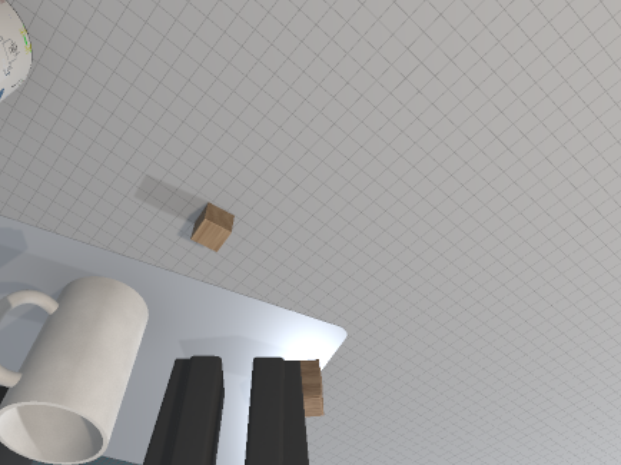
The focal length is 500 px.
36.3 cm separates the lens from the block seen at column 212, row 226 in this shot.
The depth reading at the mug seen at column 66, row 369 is 34.1 cm.
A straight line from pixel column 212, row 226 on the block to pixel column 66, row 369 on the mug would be 14 cm long.
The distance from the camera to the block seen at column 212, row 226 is 36.3 cm.
